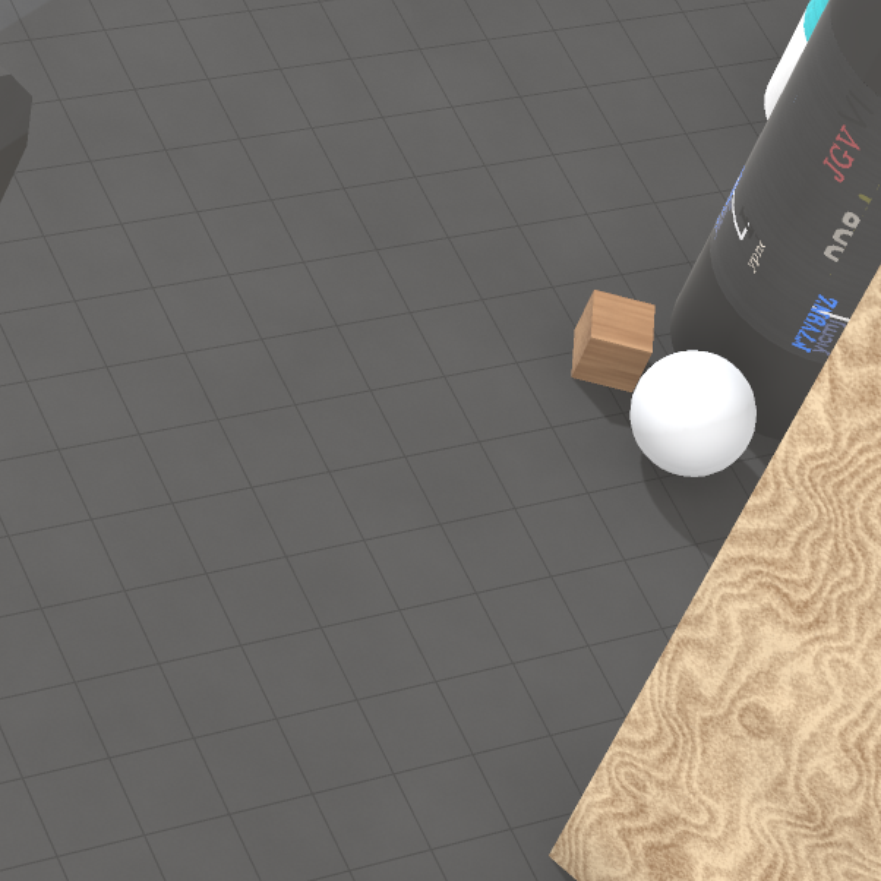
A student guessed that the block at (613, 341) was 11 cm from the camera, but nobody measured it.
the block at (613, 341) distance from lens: 126 cm
